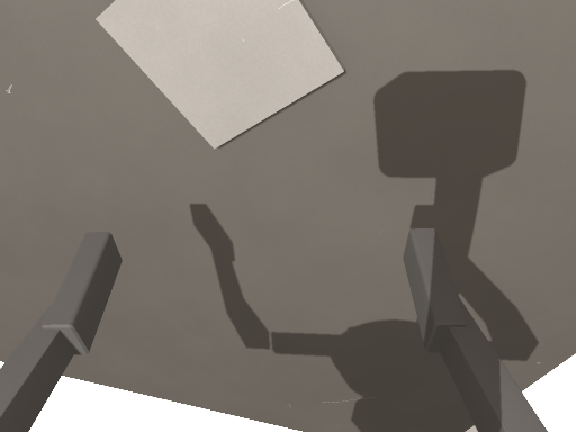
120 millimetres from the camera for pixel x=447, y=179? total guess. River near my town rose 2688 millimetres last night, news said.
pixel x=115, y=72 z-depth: 151 millimetres
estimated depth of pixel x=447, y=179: 164 millimetres
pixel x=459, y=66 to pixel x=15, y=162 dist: 171 millimetres
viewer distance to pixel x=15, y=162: 183 millimetres
